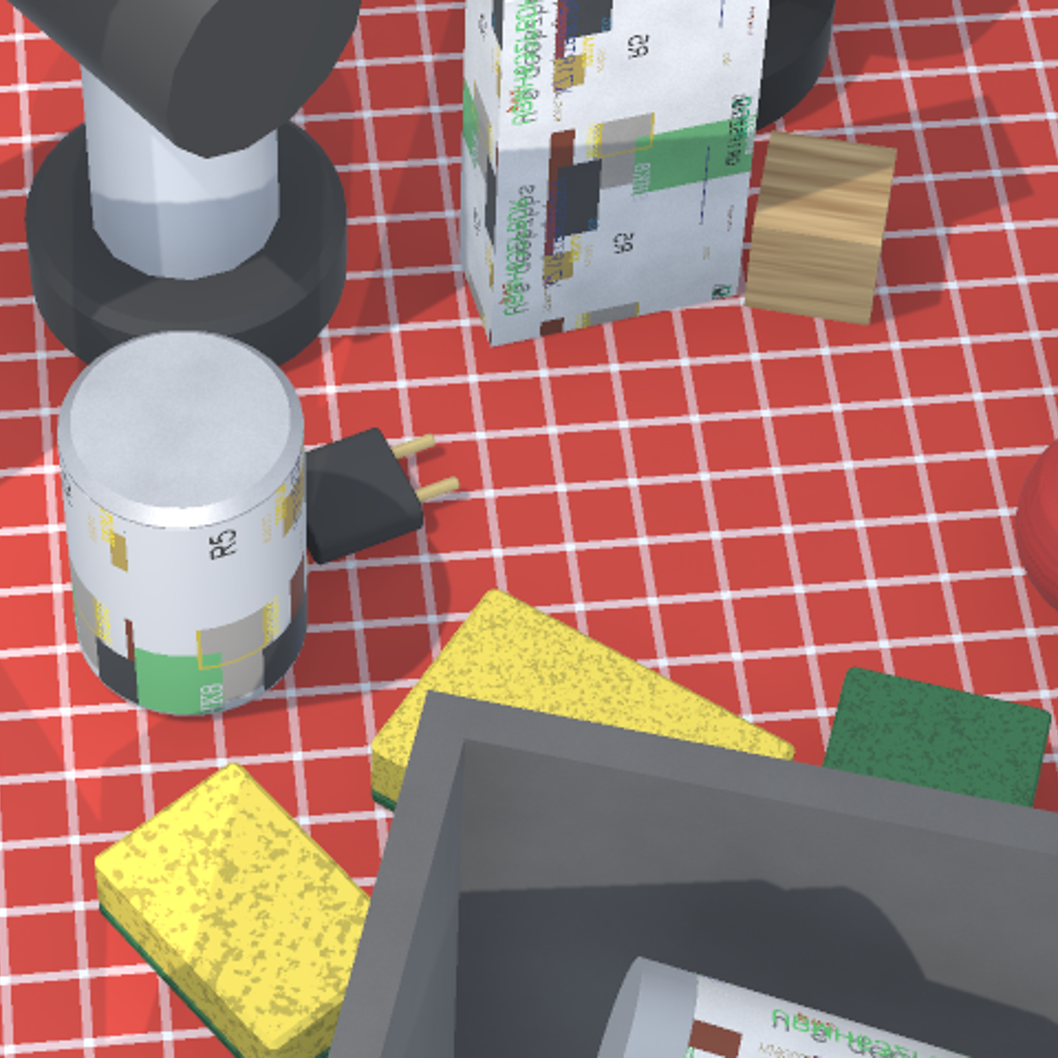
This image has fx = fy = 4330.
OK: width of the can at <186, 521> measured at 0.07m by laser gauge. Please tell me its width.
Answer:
No need to estimate: it's 0.07m.
